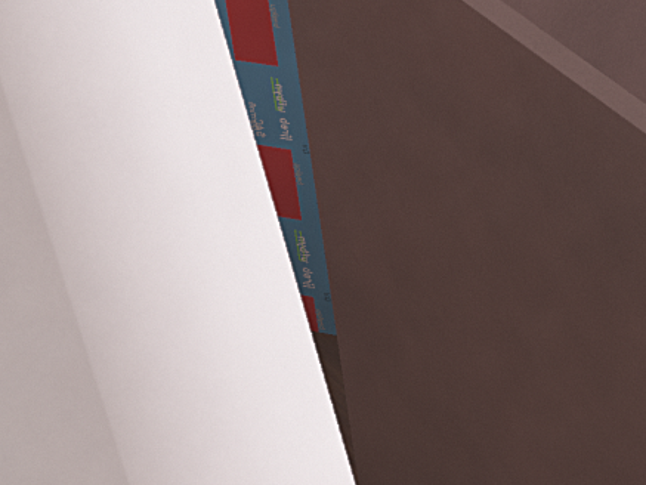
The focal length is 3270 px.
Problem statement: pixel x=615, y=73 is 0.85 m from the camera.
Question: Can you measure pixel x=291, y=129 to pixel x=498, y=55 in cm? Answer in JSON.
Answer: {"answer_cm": 20.8}

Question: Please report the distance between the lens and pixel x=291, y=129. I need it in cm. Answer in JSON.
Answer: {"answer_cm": 89.9}

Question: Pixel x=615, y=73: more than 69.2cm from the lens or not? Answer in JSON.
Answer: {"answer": true}

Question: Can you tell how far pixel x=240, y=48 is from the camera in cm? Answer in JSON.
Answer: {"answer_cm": 88.6}

